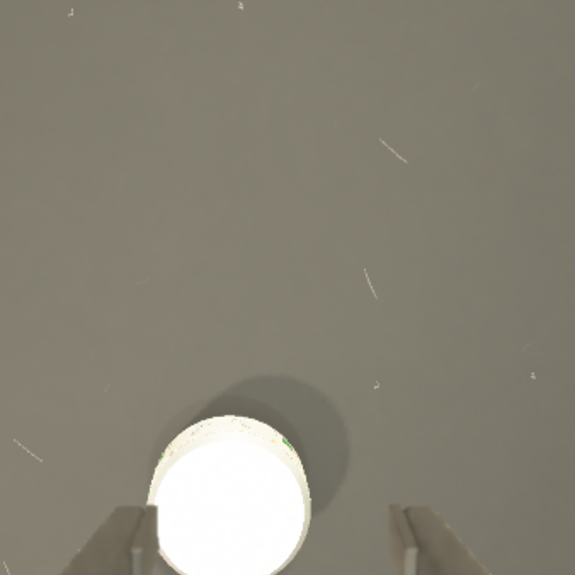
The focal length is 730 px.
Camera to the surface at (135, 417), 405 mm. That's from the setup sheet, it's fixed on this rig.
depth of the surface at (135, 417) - 405 mm.
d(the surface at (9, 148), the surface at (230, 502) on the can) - 218 mm.
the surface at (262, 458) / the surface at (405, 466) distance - 91 mm.
